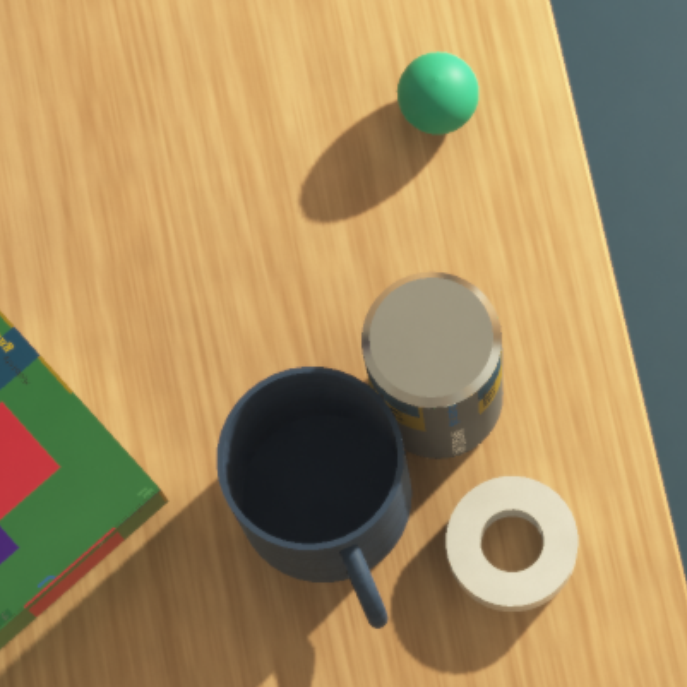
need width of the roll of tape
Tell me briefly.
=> 6.4 centimetres wide.
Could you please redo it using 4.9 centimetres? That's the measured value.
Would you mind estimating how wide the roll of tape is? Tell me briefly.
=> 4.9 centimetres wide.
